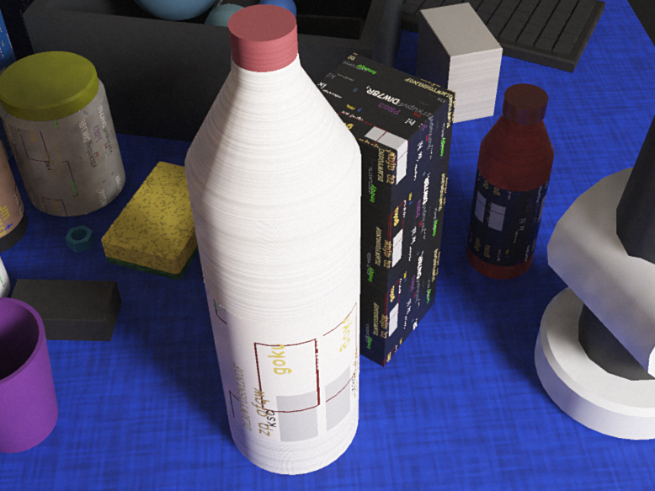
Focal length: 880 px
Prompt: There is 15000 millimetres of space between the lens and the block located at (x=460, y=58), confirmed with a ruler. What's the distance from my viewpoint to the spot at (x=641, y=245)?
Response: Roughly 510 millimetres.

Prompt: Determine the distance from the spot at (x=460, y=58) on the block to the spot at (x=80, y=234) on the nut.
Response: ~359 millimetres

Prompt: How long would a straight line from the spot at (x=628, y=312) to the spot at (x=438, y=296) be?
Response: They're about 187 millimetres apart.

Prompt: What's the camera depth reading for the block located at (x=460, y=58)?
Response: 15000 millimetres can't be right. It looks like about 774 millimetres.

